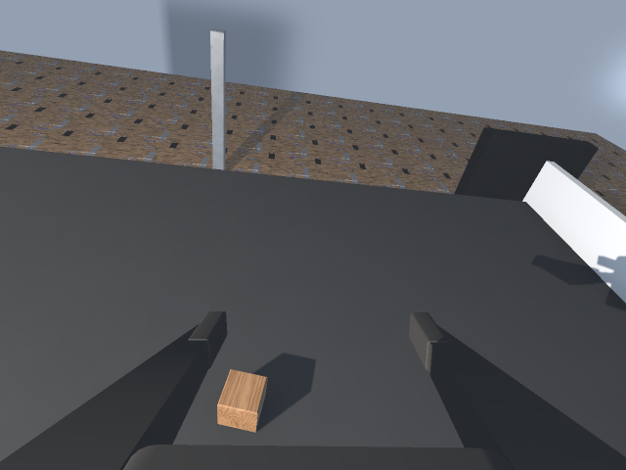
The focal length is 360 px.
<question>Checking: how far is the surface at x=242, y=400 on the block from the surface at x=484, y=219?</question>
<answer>roughly 66.7 centimeters</answer>
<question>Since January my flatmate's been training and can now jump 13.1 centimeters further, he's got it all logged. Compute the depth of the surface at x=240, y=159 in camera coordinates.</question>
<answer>roughly 278.9 centimeters</answer>
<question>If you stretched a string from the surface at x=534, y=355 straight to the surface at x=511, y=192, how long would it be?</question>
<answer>roughly 182 centimeters</answer>
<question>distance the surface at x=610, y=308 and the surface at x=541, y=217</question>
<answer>roughly 28.5 centimeters</answer>
